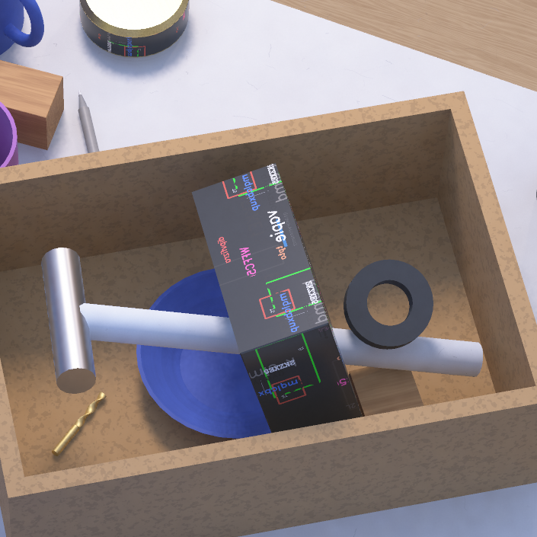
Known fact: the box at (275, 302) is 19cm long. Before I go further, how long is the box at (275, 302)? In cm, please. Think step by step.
Physical size = 19.0 cm, as given
So the length is 19.0 cm.
